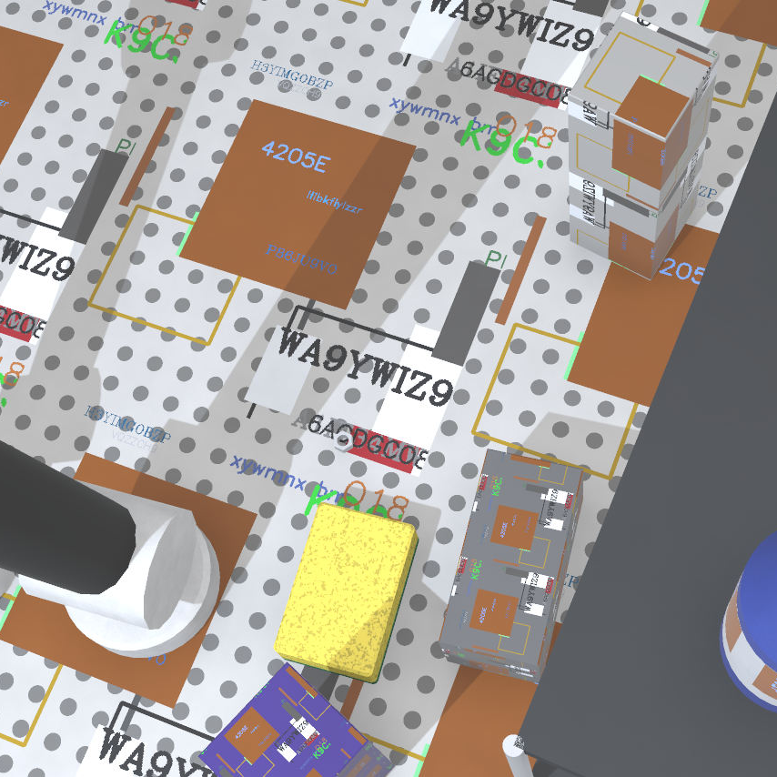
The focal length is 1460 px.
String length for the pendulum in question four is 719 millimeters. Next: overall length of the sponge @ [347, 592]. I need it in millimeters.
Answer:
107
